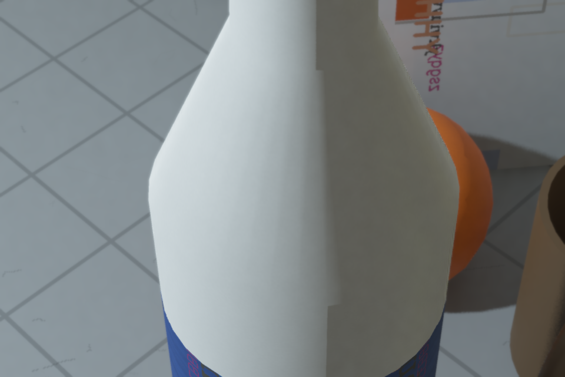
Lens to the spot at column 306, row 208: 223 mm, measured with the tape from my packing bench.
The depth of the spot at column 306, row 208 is 223 mm.
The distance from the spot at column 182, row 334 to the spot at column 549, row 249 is 138 mm.
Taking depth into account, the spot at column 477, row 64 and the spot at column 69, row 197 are 158 mm apart.
